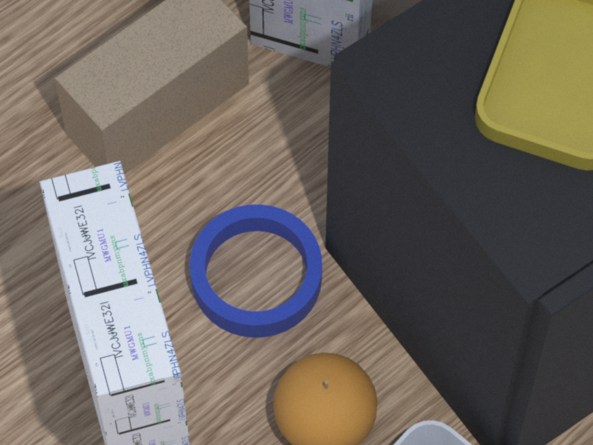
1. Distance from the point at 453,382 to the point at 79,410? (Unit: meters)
roughly 0.27 m
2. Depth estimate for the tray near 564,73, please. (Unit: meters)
roughly 1.44 m
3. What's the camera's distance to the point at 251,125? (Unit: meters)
roughly 1.75 m
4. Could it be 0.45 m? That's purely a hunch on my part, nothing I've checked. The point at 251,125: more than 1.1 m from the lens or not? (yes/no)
yes
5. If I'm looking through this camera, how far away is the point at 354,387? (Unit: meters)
roughly 1.59 m
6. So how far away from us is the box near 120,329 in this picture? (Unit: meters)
roughly 1.45 m
